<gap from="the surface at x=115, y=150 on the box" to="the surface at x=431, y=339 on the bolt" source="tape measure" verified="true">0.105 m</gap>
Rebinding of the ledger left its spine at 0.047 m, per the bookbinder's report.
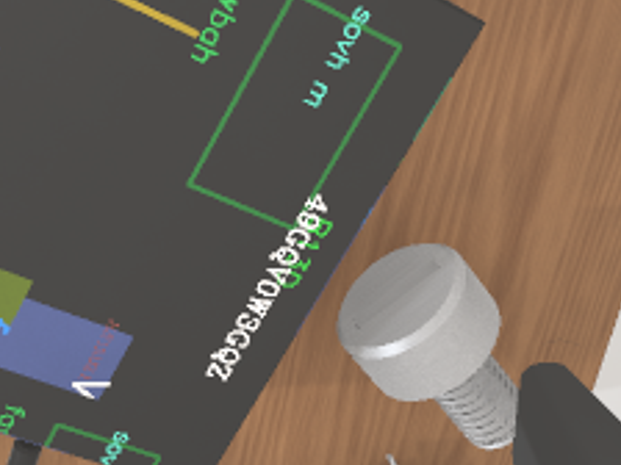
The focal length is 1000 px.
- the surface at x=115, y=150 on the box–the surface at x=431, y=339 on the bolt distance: 0.105 m.
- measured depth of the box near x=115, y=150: 0.225 m.
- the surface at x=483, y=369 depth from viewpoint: 0.305 m.
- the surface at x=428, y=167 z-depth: 0.304 m.
